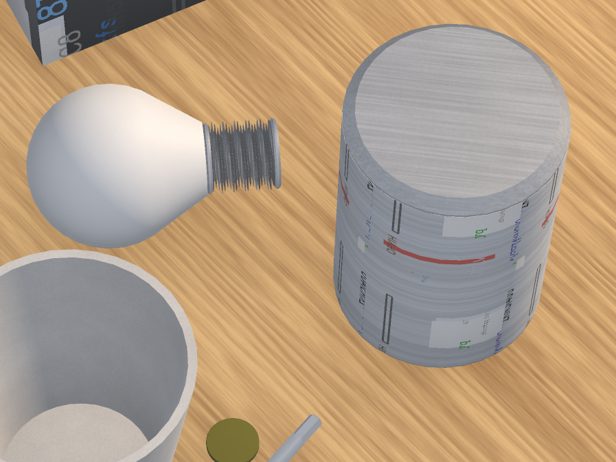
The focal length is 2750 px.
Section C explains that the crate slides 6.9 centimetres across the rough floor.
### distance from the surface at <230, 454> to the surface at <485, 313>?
10 centimetres.

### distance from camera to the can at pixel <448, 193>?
86.6 centimetres.

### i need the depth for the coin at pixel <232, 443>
93.9 centimetres.

